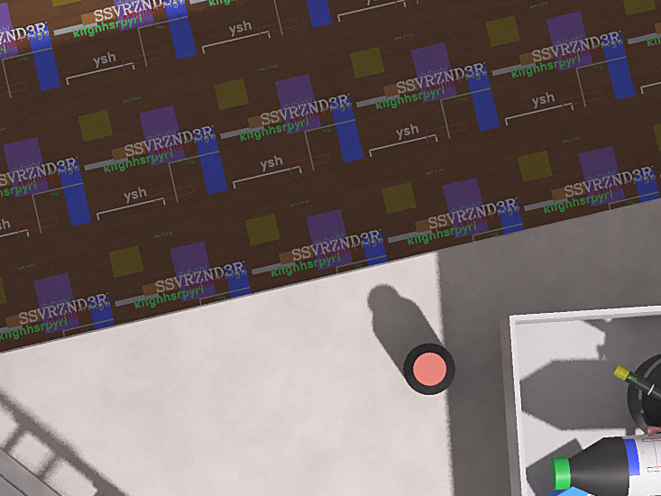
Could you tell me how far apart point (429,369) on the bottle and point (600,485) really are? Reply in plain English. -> Approximately 0.19 m.
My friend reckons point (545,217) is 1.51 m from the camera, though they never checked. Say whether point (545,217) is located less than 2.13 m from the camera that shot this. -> No
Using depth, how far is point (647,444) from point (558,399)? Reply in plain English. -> Roughly 0.18 m in a straight line.
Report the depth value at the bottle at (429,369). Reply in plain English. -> About 2.08 m from the camera.
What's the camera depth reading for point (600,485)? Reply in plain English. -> I'd estimate 2.03 m.
